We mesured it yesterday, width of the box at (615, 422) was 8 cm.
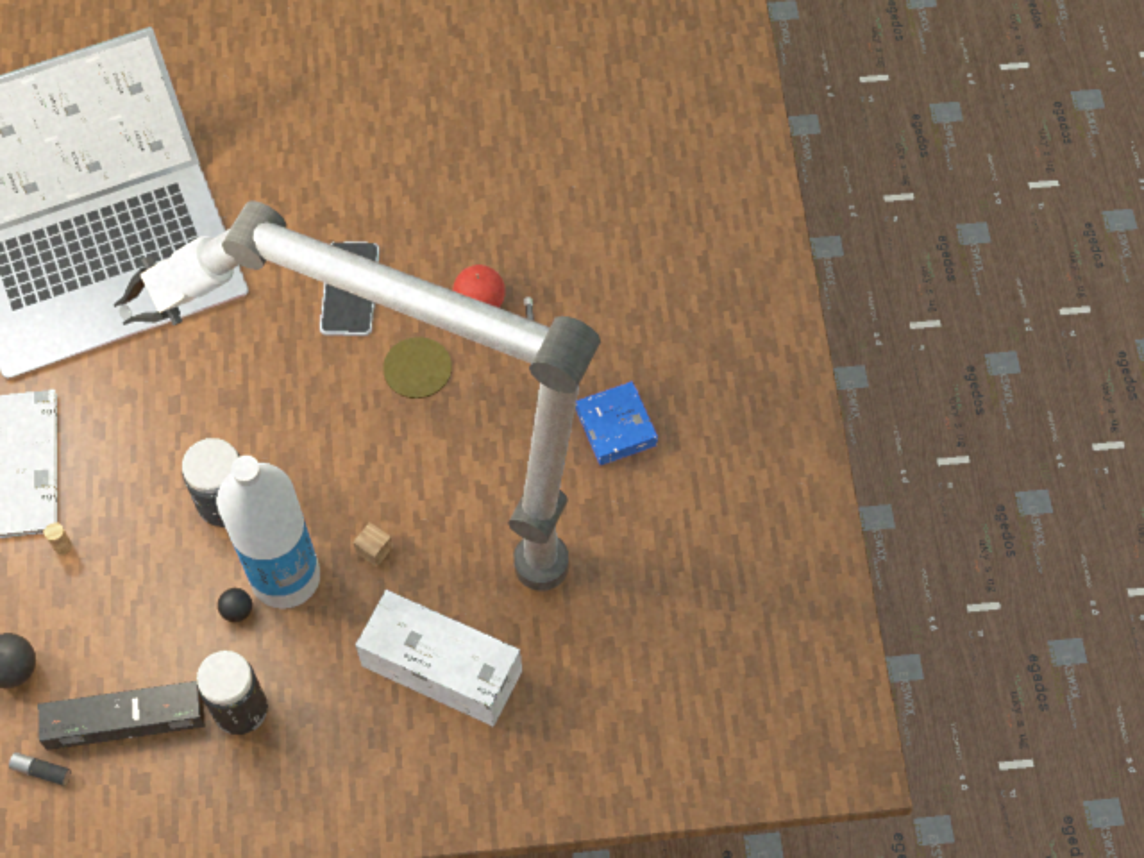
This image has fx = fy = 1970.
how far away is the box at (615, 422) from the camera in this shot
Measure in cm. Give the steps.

True size ~ 8.0 cm (from the question)
Opposite edges: (586, 435), (646, 411)
Size in the image = sqrt((646 - 586)**2 + (435 - 411)**2) = 65 px
Distance from the camera = focal length * true size / size in the image = 1970 * 8.0 / 65 = 242.5 cm
